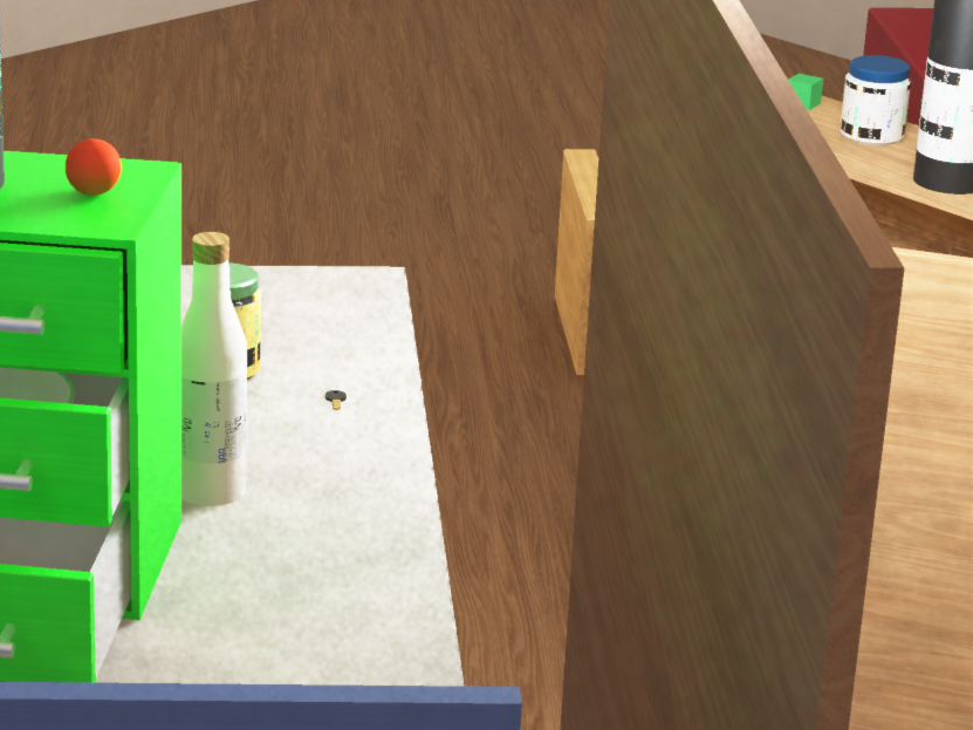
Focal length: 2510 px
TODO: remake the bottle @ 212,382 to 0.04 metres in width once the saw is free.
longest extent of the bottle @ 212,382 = 0.24 metres
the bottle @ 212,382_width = 0.05 metres
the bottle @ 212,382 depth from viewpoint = 2.08 metres
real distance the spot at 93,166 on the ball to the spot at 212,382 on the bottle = 0.27 metres
